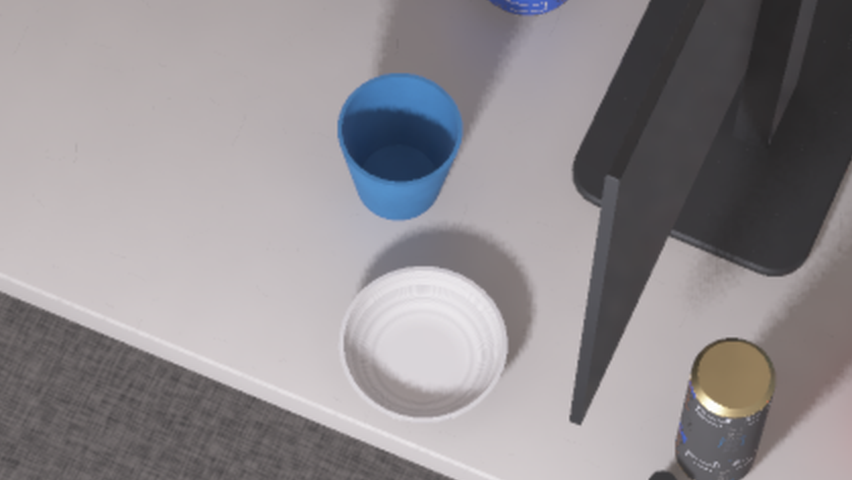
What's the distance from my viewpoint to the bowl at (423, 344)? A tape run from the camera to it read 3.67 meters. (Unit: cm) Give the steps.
Depth = 367.0 cm (as stated)
So the depth is 367.0 cm.
